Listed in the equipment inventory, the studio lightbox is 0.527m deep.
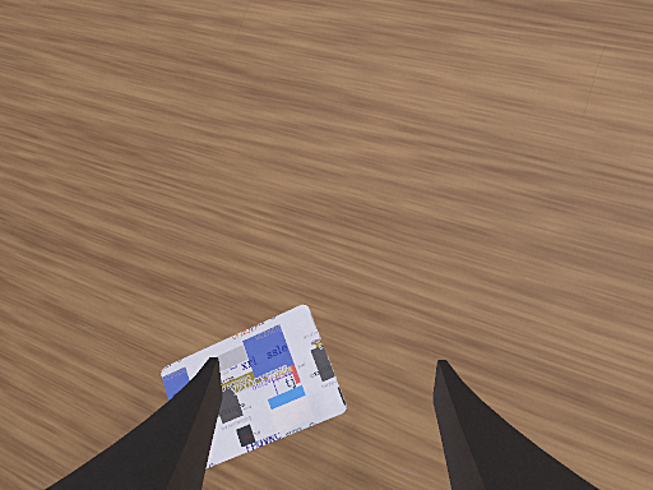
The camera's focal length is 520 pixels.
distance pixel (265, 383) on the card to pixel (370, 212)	0.097m
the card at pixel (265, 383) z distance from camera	0.249m
